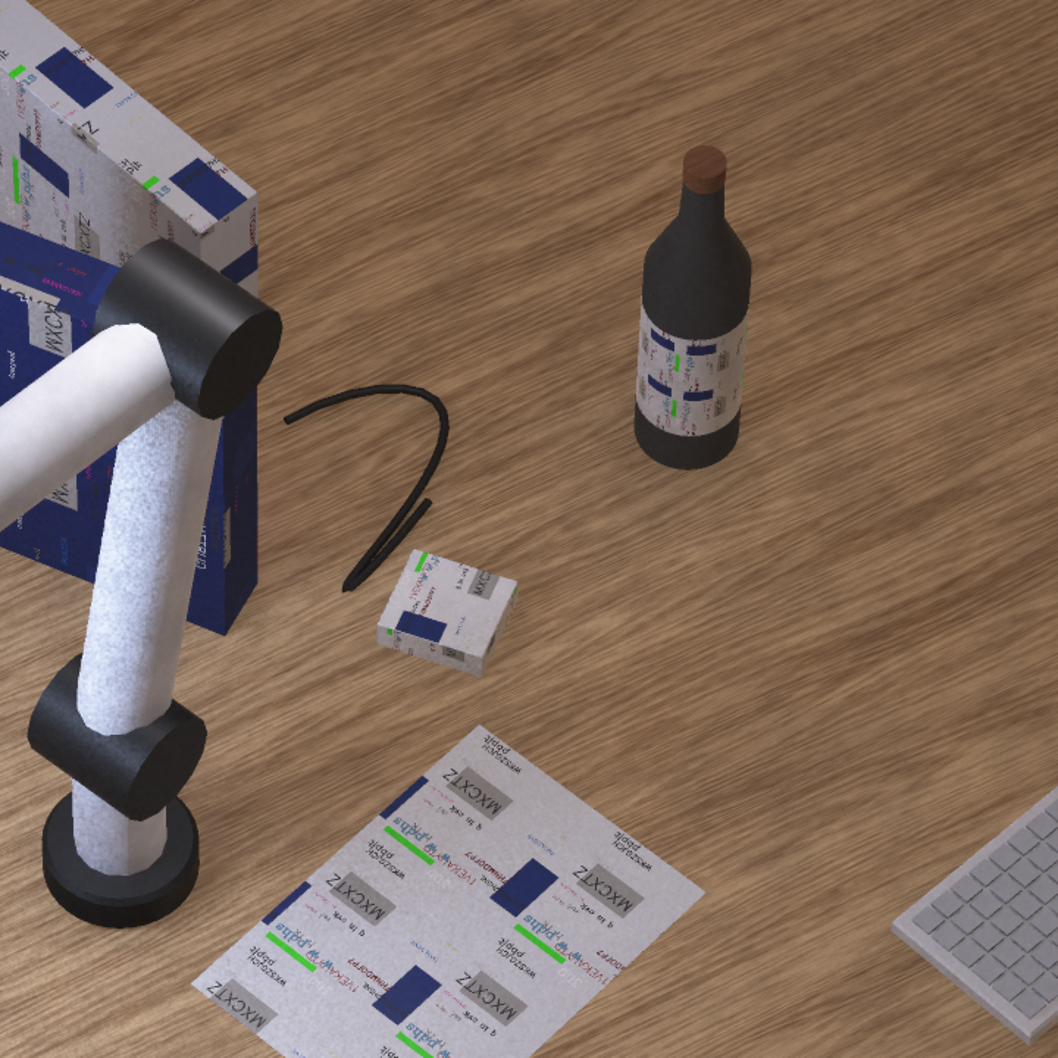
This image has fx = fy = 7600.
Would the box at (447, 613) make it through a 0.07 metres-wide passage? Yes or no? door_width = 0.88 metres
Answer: no
